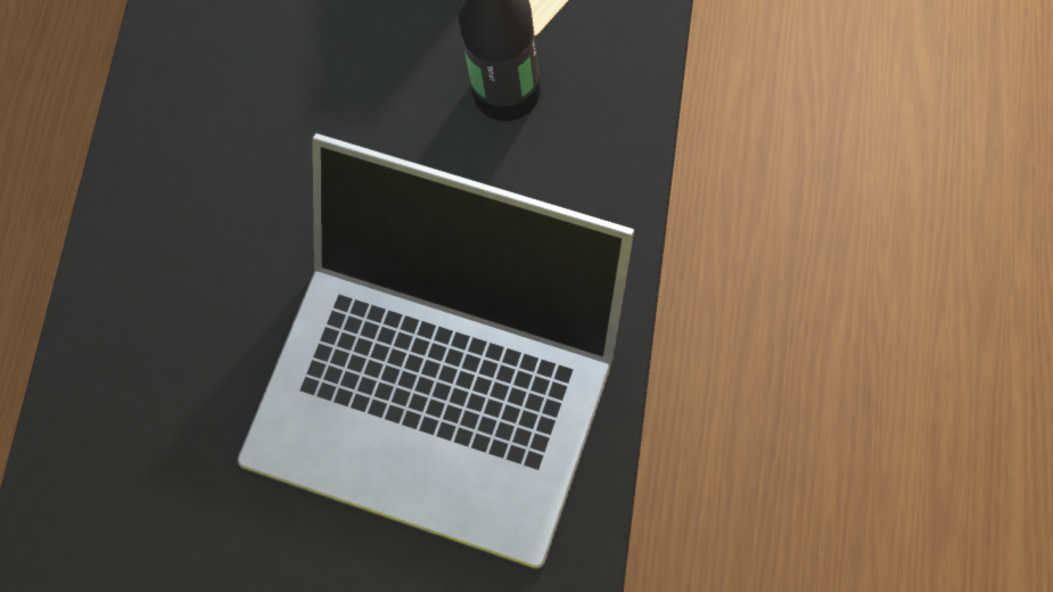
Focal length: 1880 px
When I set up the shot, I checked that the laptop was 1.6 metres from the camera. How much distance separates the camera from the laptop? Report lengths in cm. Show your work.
Depth = 160.0 cm (as stated)
Answer: 160.0 cm
